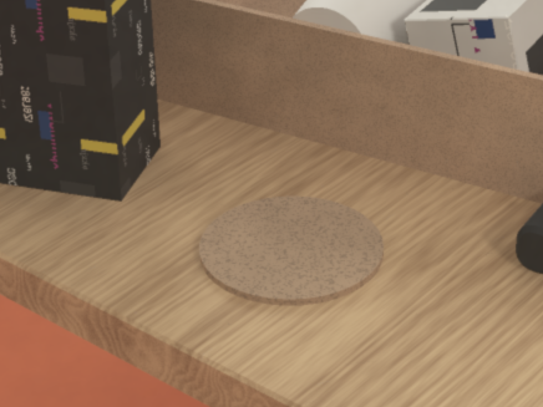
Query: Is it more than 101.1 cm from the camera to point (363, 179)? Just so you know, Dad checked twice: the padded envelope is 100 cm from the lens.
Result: No
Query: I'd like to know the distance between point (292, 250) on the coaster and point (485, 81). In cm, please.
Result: Around 13.9 cm
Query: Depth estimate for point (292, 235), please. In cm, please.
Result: Around 81 cm
